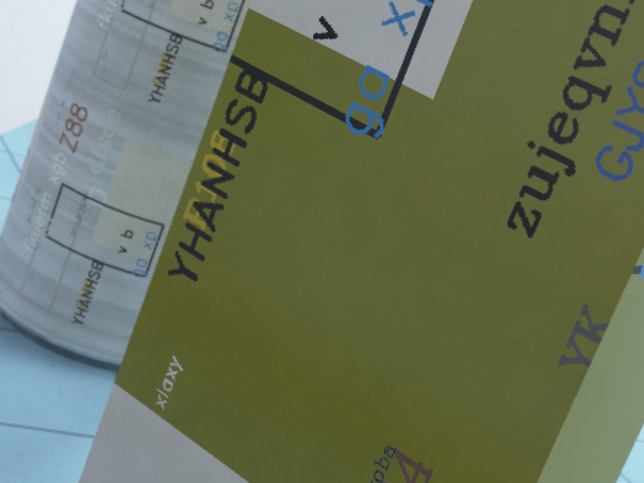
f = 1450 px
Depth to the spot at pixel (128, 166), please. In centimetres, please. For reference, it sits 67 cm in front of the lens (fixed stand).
67 cm
